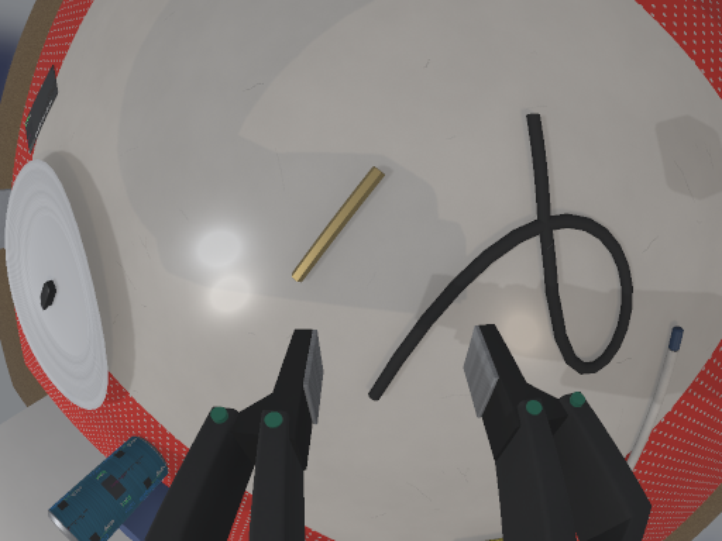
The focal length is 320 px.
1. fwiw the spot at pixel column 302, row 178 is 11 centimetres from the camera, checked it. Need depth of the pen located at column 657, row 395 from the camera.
Approx. 9.5 centimetres.
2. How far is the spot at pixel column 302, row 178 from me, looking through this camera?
11 centimetres.
